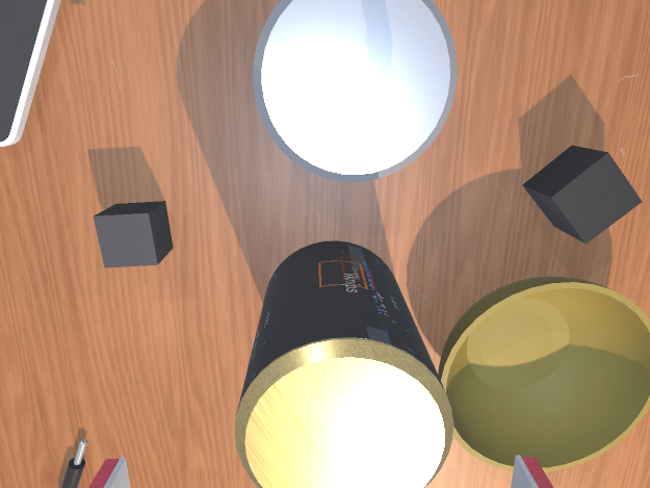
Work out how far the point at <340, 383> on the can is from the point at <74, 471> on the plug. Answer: 8.9 in.
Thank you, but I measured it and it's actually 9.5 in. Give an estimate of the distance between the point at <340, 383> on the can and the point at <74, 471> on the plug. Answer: 9.5 in.
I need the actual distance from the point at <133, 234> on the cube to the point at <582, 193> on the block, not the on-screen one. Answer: 8.7 in.
